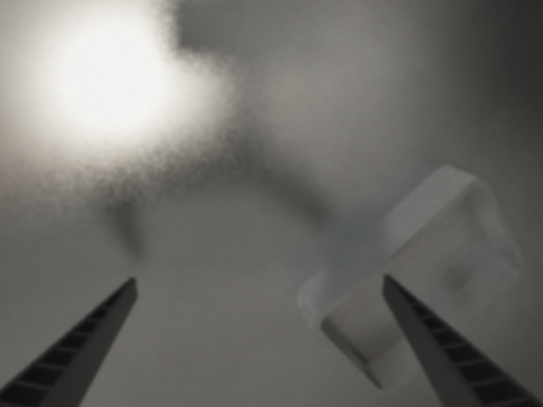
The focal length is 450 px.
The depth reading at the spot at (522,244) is 240 mm.
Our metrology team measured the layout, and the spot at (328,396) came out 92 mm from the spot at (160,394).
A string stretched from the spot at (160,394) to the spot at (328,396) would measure 92 mm.
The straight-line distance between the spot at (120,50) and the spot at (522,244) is 235 mm.
